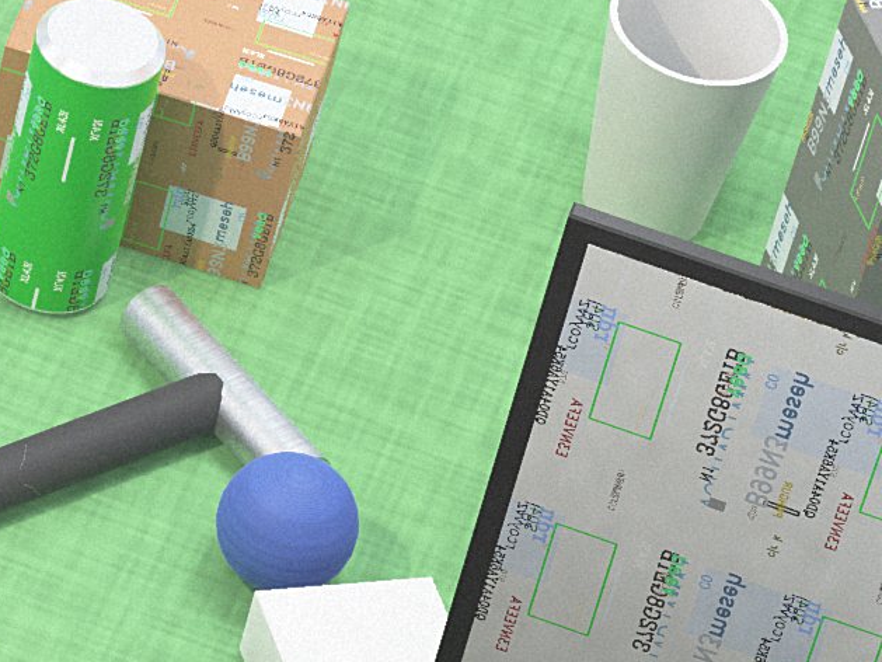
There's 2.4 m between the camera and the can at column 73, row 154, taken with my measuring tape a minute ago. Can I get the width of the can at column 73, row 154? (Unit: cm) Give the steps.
Depth = 240.0 cm (from the question)
Edges: (11, 140), (136, 171)
Apparent size = sqrt((136 - 11)**2 + (171 - 140)**2) = 129 px
Focal length ~ 7550 px
True size = depth * apparent size / focal length = 240.0 * 129 / 7550 = 4.1 cm
